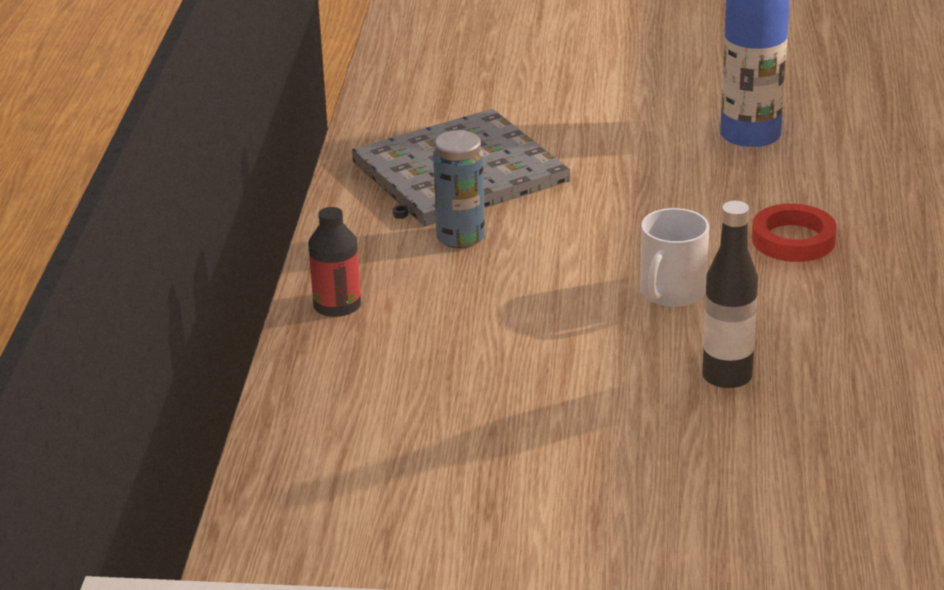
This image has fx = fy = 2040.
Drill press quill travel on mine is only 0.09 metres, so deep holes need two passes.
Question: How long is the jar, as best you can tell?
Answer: Around 0.16 metres

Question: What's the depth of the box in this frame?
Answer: Around 2.85 metres

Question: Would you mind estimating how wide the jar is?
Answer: Around 0.06 metres

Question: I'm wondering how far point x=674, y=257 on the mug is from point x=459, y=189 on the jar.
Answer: Around 0.31 metres

